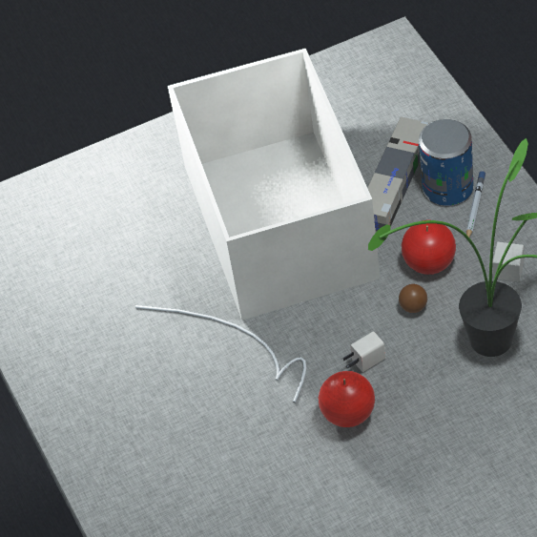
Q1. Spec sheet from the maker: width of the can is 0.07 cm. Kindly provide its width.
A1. It looks closer to 0.07 m, so I'd double-check that 0.07 cm.

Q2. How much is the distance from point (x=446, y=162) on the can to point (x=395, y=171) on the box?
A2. 0.1 m

